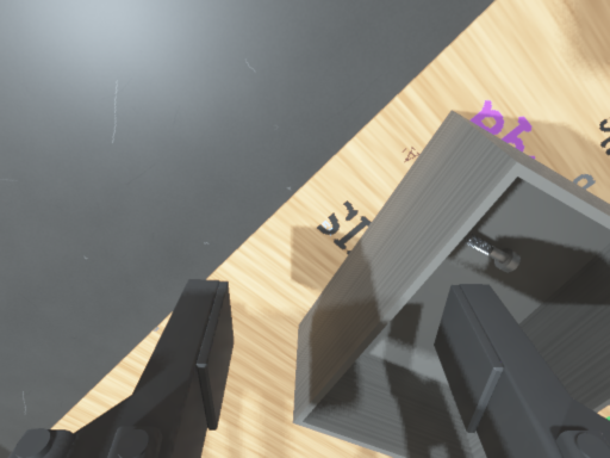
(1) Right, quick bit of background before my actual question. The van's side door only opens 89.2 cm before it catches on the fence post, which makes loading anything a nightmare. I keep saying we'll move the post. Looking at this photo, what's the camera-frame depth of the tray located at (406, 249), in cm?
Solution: roughly 10.2 cm
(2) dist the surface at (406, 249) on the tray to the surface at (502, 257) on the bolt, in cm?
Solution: roughly 4.8 cm
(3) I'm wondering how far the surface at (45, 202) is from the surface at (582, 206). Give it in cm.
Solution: roughly 15.9 cm
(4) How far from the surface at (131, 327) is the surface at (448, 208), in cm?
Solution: roughly 13.9 cm
